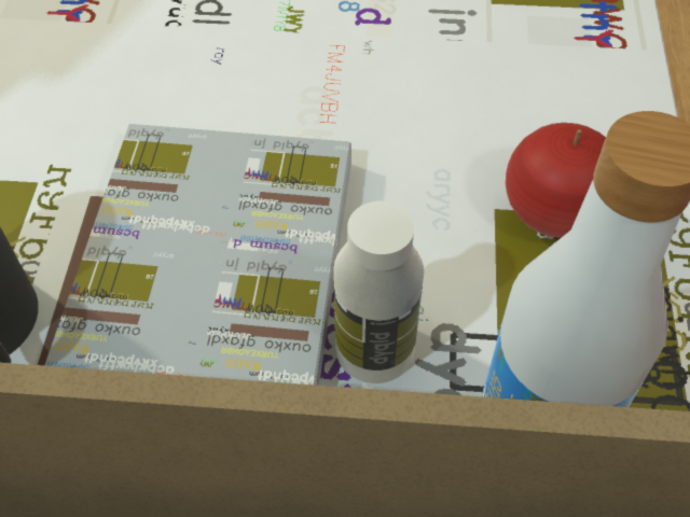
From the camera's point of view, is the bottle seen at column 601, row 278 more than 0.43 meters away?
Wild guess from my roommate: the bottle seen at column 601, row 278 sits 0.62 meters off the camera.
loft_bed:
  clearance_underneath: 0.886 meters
no
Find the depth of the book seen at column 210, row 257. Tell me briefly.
I'd say 0.494 meters.
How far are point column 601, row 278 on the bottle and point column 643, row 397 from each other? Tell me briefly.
0.201 meters
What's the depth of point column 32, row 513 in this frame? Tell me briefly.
Around 0.383 meters.
